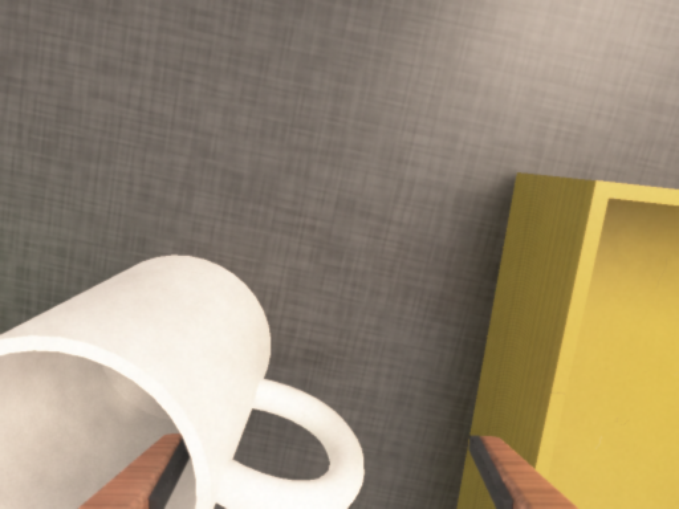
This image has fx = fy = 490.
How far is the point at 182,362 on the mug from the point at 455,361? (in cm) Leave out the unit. 10.7
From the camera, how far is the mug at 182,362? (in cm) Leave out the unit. 11.2
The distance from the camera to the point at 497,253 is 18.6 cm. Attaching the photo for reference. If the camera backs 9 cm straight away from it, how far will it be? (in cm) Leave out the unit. 27.6
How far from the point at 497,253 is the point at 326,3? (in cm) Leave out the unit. 10.8
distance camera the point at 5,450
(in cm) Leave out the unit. 13.9
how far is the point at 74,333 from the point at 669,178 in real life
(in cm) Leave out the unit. 19.6
